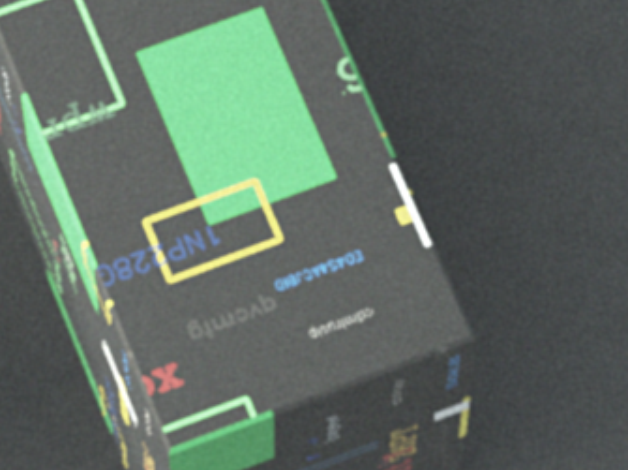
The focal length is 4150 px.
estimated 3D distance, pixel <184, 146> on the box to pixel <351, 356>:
5.2 centimeters
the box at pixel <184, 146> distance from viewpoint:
77.5 centimeters
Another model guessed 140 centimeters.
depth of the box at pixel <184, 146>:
77.5 centimeters
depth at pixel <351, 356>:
76 centimeters
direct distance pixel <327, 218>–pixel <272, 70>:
3.2 centimeters
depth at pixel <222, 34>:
78.4 centimeters
